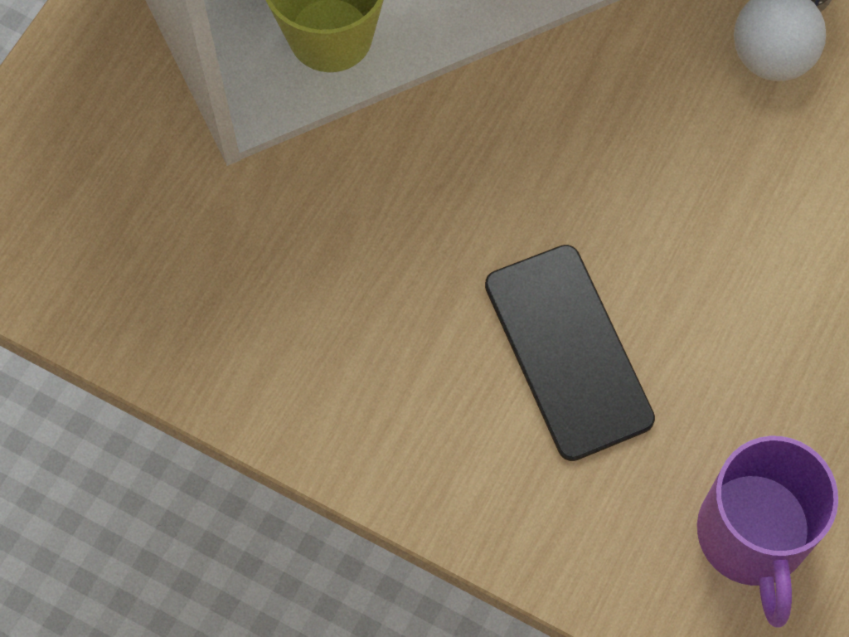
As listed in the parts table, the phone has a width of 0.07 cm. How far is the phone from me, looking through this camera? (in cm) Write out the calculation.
0.07 cm can't be right, so I'll go by the picture.
True span: about 7.1 cm
Edges: (523, 372), (615, 331)
Apparent span = sqrt((615 - 523)^2 + (372 - 331)^2) = 101 px
Focal length: about 1830 px
Distance = focal length * true span / apparent span = 1830 * 7.1 / 101 = 128.6 cm
